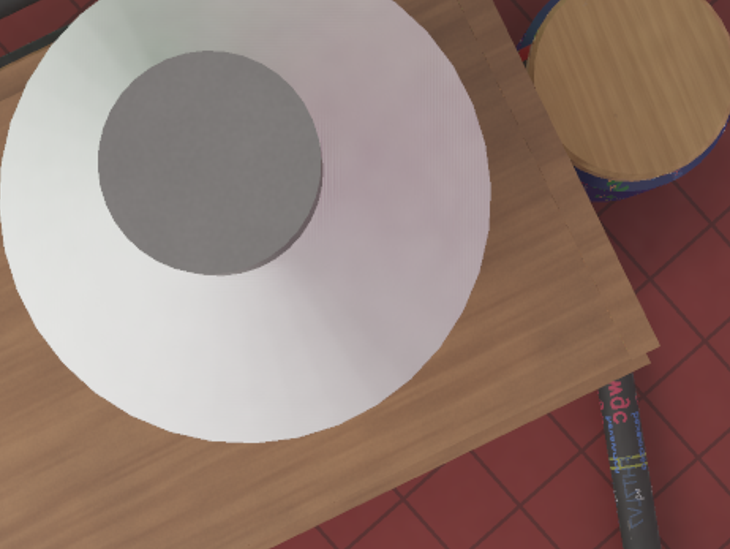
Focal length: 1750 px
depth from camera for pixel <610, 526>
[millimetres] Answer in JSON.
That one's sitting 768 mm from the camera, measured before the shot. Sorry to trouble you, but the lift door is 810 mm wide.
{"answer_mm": 768}

